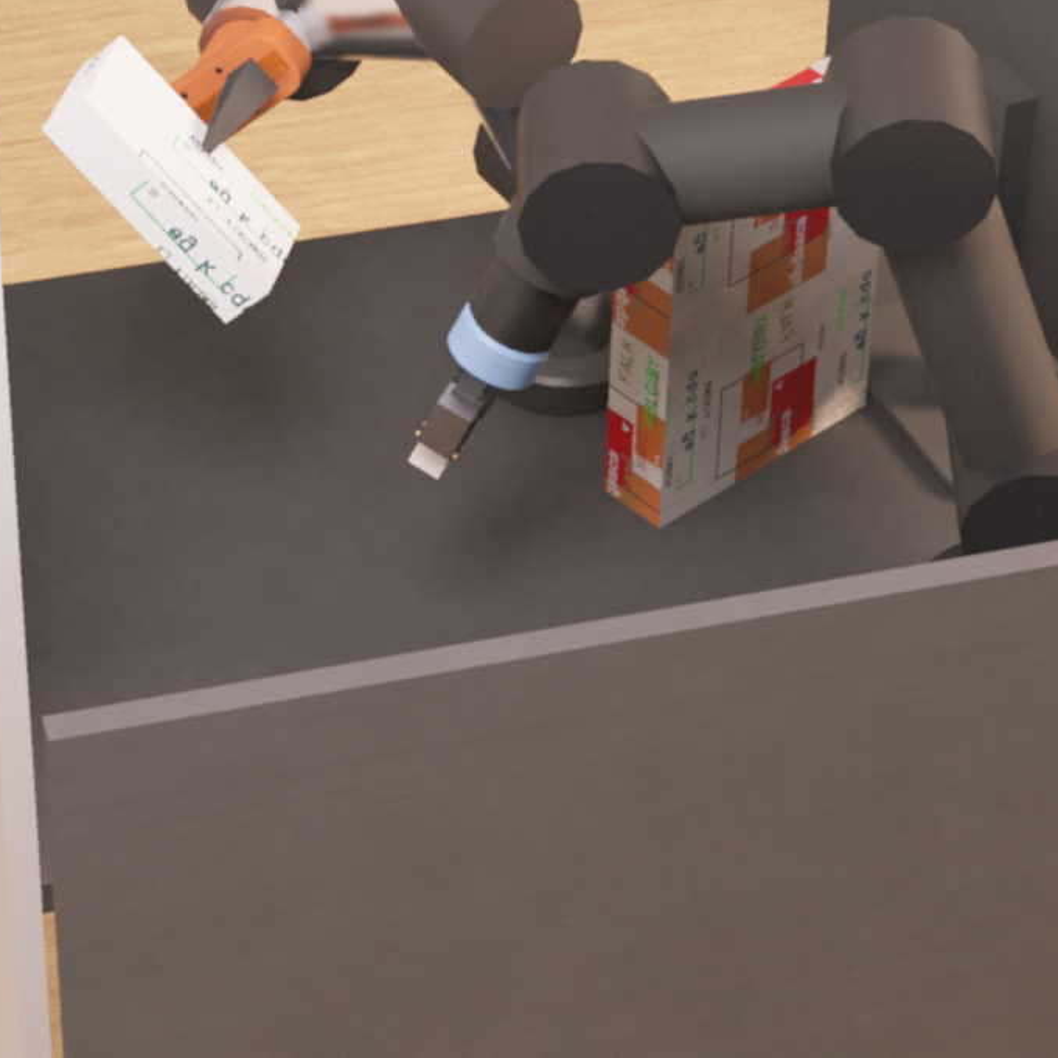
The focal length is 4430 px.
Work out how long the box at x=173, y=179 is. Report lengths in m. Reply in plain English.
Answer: About 0.18 m.
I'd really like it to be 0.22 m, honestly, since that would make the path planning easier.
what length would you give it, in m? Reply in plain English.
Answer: Roughly 0.18 m.
